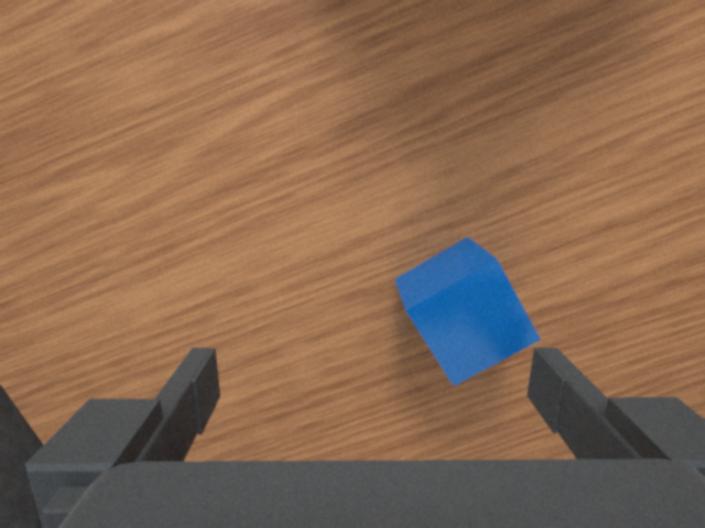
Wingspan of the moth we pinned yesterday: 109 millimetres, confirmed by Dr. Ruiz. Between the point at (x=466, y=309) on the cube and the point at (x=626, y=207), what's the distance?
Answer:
Approx. 91 millimetres
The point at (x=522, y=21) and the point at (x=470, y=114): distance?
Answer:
Approx. 38 millimetres
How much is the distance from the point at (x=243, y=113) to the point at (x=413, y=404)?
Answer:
Approx. 154 millimetres
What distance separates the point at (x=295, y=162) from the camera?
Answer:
Approx. 170 millimetres
